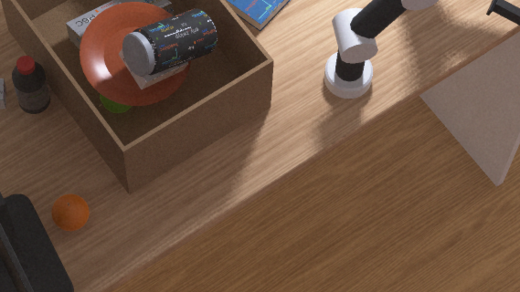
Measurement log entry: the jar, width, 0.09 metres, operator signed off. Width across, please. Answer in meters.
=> 0.09 metres
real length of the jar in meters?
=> 0.18 metres
